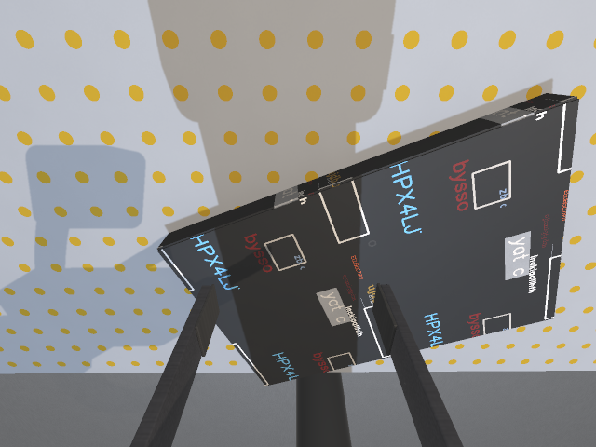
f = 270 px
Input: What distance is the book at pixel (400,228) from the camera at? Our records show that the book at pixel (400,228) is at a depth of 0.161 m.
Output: 0.161 m
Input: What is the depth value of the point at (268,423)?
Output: 1.66 m
